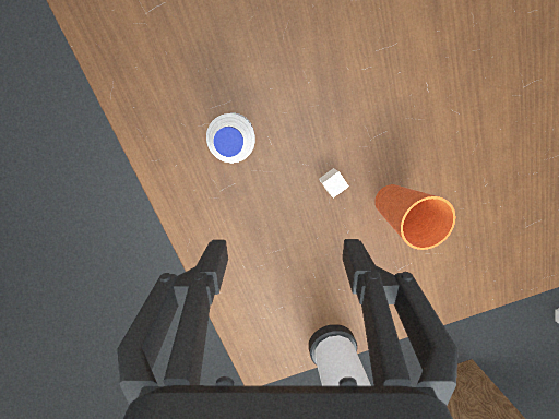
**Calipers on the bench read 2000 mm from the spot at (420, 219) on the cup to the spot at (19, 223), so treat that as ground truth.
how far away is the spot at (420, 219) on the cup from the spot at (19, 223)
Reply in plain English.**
2000 mm

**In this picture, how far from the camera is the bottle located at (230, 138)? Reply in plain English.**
That's 365 mm.

